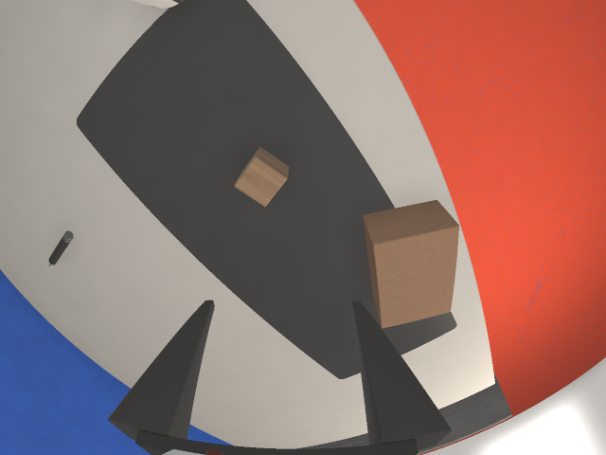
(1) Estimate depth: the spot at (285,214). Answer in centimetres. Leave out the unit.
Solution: 36.9
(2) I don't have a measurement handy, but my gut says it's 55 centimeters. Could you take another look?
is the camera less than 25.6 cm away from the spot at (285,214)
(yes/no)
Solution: No.
